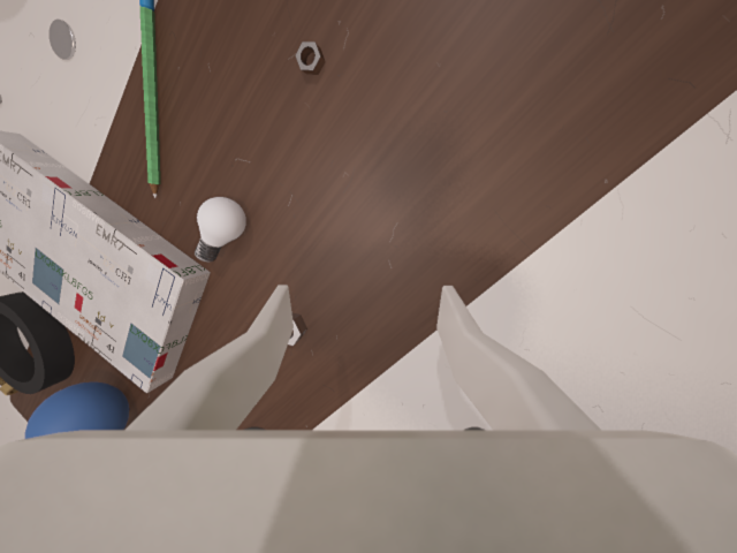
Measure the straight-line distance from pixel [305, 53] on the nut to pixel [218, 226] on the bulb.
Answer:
roughly 10.9 centimetres
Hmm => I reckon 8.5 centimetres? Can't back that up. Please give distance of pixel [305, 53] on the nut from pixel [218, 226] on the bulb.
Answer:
roughly 10.9 centimetres
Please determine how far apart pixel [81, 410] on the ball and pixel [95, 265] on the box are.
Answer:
roughly 12.6 centimetres
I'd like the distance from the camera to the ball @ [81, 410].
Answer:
roughly 24.6 centimetres
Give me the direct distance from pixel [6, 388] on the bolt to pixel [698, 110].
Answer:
roughly 62.2 centimetres
